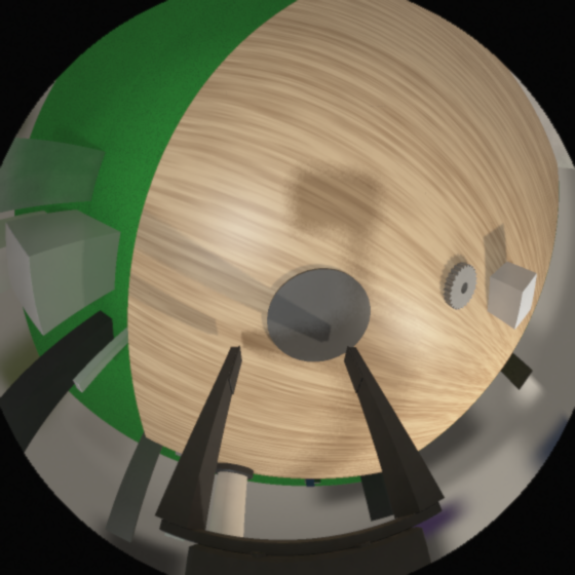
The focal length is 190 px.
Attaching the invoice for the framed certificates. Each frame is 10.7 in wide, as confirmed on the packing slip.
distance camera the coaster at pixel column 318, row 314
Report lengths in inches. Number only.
5.8

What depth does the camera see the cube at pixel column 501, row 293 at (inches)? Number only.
5.1

